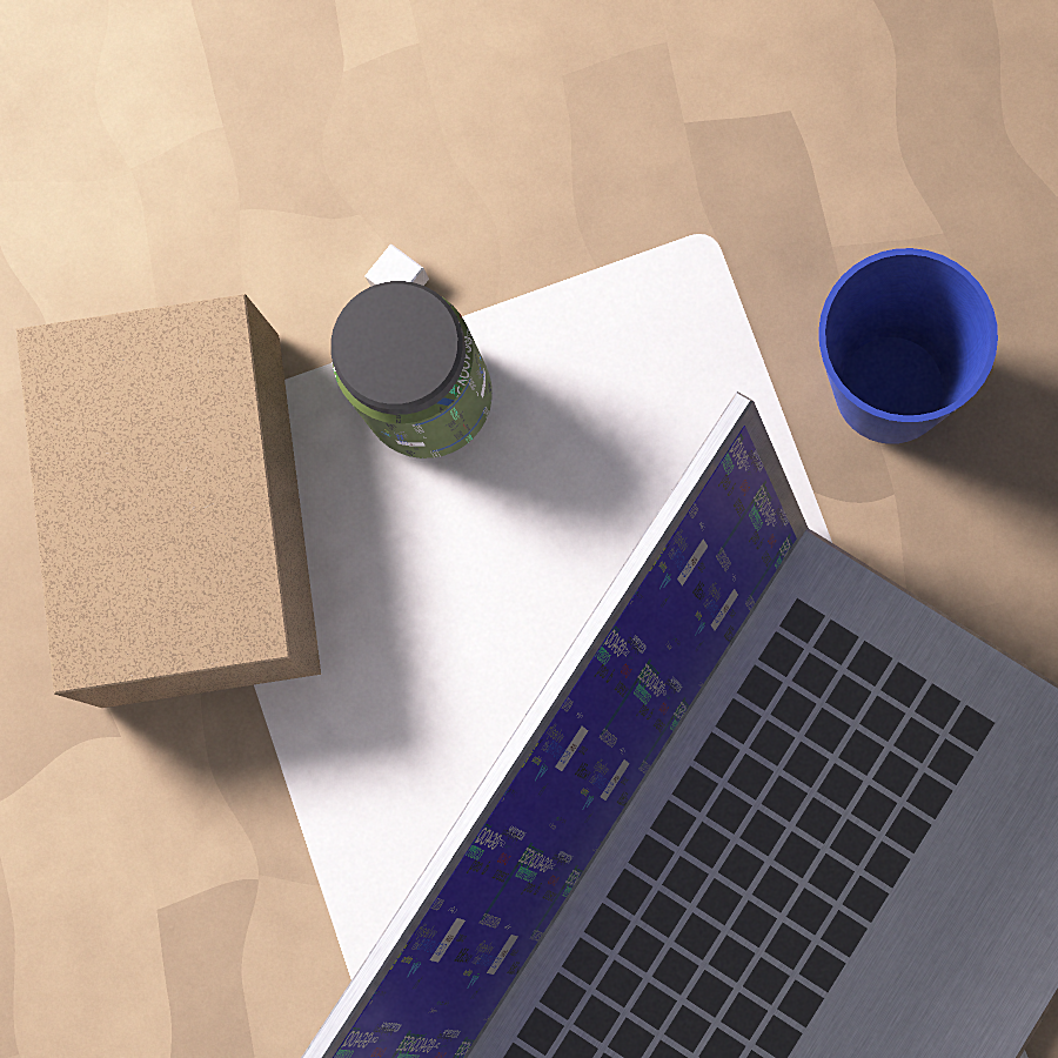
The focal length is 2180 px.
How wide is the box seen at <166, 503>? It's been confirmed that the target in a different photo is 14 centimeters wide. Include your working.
Depth ≈ 101.6 cm
Edge pixels: (35, 518), (297, 485)
Size in pixels = √((297 - 35)² + (518 - 485)²) = 264 px
Actual size = depth × size in pixels / focal length = 101.6 × 264 / 2180 = 12.3 cm
